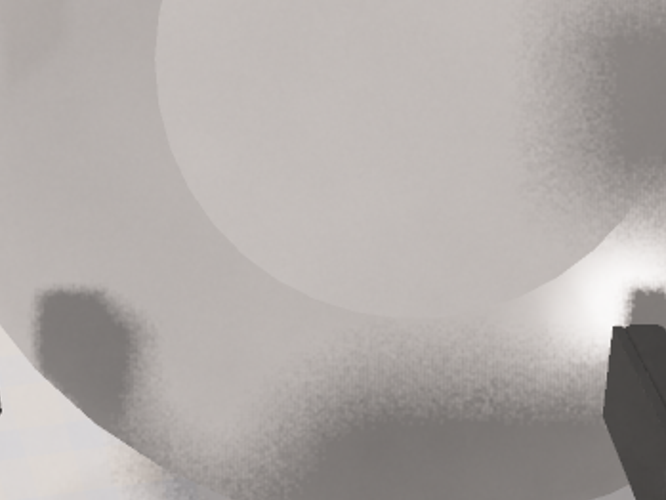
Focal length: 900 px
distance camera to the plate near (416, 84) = 144 millimeters
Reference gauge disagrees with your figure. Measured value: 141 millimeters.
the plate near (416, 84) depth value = 141 millimeters
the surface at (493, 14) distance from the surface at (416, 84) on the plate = 16 millimeters
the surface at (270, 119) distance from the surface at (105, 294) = 38 millimeters
